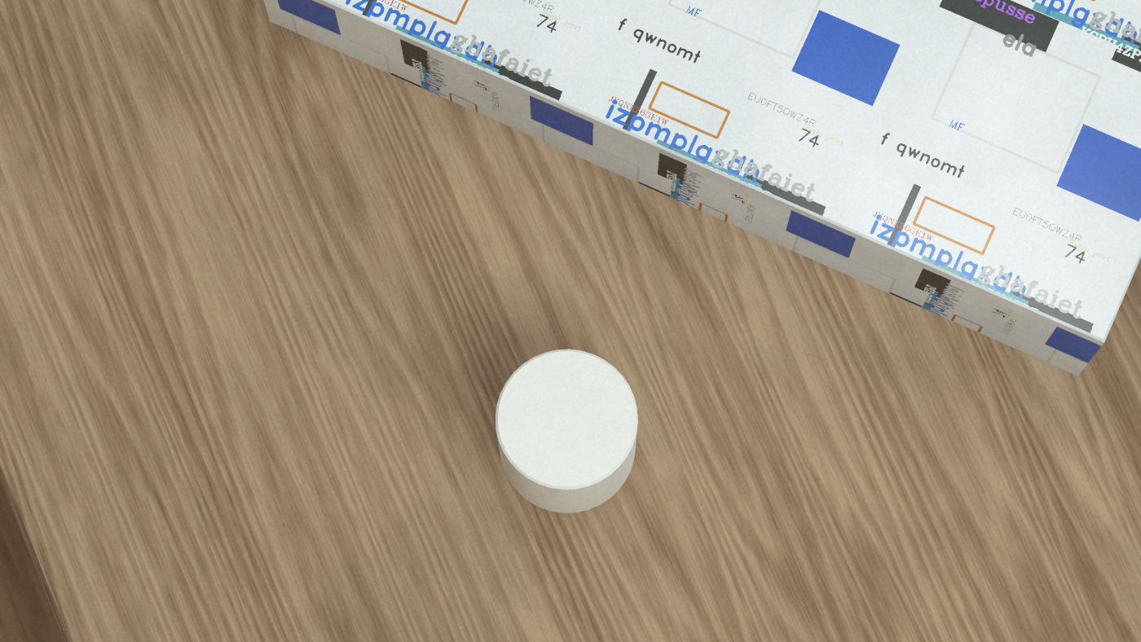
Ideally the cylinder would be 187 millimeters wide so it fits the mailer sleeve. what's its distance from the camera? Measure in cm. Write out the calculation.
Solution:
Actual size ≈ 4.4 cm
Opposite edges: (496, 431), (636, 431)
Size in pixels = 636 - 496 = 140 px
Focal length ≈ 3250 px
Depth = focal length * actual size / size in pixels = 3250 * 4.4 / 140 = 102.1 cm
